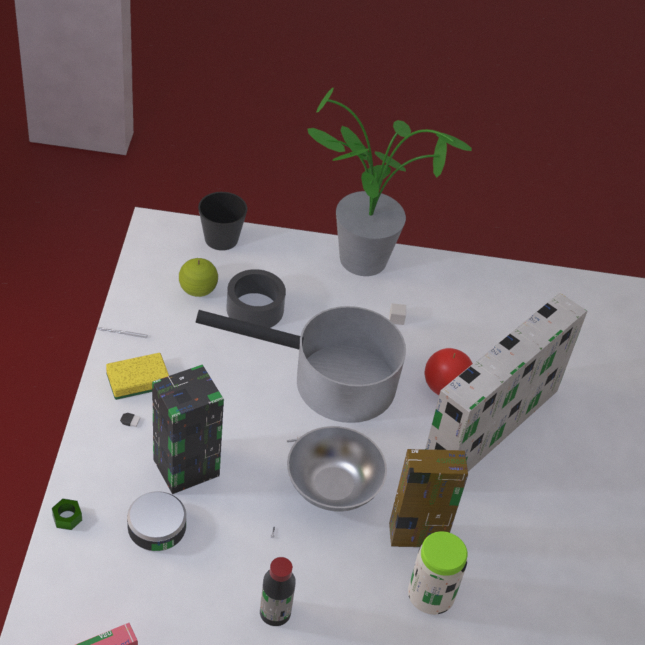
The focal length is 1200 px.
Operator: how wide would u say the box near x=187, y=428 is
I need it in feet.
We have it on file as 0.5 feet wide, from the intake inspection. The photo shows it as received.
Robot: 0.5
